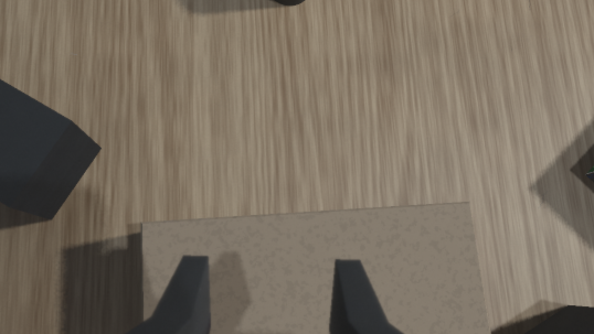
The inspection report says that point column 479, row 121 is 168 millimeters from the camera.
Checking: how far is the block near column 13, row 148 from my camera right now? 121 millimeters
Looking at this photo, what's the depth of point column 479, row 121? 168 millimeters
